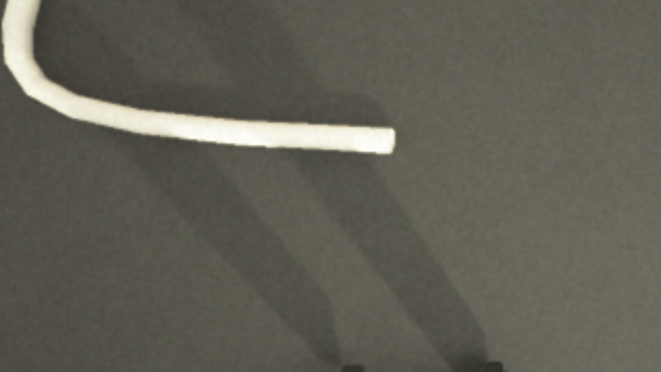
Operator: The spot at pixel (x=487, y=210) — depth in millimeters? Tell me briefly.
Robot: About 103 mm from the camera.
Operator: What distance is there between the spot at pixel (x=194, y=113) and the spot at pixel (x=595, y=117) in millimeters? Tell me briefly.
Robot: Around 96 mm, point to point.
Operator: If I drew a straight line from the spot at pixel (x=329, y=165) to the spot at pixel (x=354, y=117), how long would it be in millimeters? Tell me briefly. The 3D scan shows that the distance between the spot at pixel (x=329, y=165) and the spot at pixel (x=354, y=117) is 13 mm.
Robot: No need to estimate: it's 13 mm.
